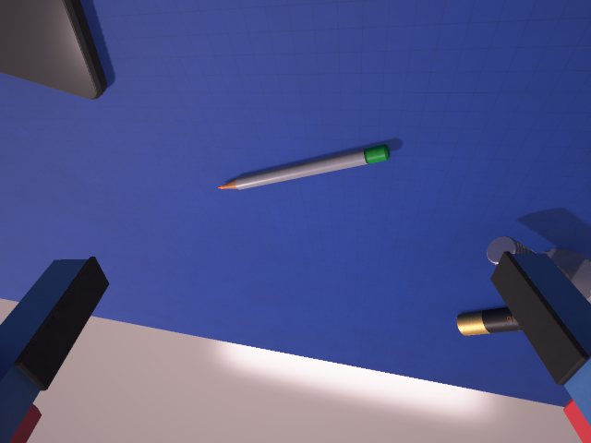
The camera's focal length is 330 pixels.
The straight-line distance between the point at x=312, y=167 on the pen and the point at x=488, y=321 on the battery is 20.3 centimeters.
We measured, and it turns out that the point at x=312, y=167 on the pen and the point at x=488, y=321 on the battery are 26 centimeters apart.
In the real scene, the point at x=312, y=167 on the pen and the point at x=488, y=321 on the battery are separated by 26 centimeters, point to point.
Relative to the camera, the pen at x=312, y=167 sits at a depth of 21.4 centimeters.
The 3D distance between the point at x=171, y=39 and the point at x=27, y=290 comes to 86.6 centimeters.
